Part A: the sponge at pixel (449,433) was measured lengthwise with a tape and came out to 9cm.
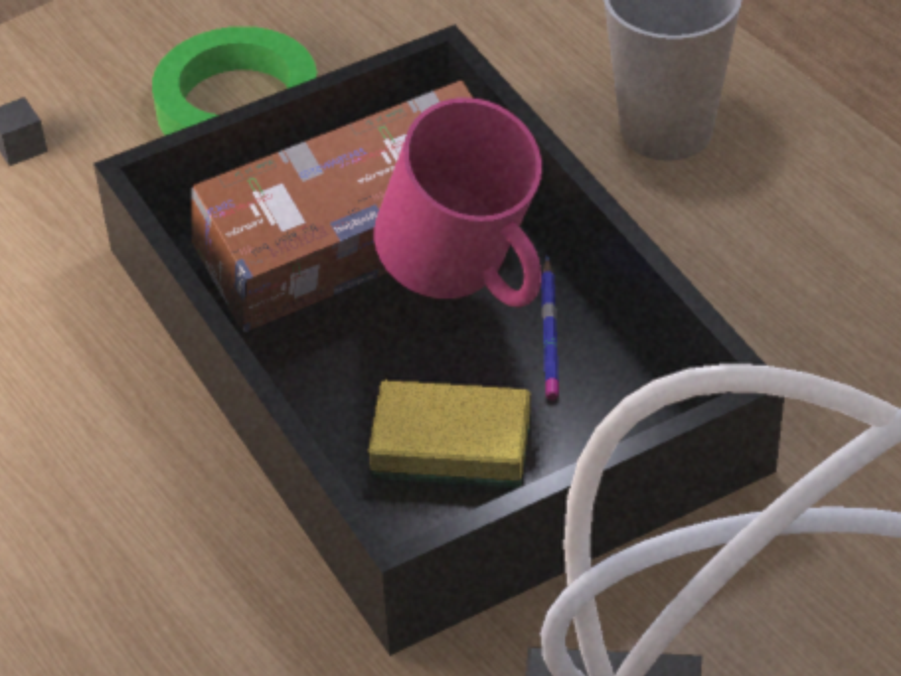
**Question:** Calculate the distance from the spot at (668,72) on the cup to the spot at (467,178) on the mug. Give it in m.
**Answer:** about 0.16 metres

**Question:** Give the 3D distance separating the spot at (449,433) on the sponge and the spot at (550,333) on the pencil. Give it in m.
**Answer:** about 0.12 metres

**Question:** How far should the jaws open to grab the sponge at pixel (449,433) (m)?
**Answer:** about 0.06 metres

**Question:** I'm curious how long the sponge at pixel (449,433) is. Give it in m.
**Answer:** 0.09 metres

